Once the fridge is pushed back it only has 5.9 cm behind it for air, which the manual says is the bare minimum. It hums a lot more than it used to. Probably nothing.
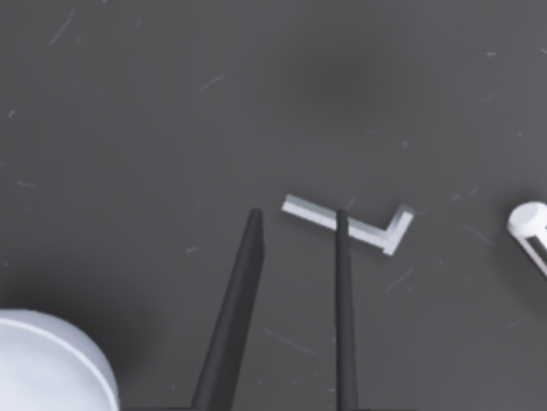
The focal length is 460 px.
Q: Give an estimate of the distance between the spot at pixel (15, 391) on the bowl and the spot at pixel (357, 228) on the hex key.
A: Measured in 3D, the distance from the spot at pixel (15, 391) on the bowl to the spot at pixel (357, 228) on the hex key is 23.1 cm.
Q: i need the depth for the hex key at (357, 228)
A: The hex key at (357, 228) is at a depth of 22.6 cm.
